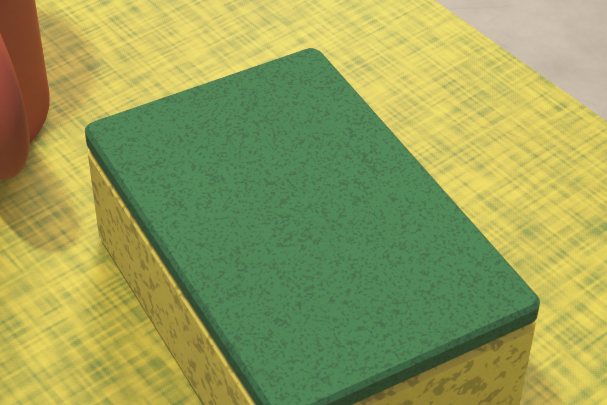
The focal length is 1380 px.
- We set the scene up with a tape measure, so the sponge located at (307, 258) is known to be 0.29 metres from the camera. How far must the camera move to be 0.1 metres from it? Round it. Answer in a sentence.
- It works out to 0.19 metres.
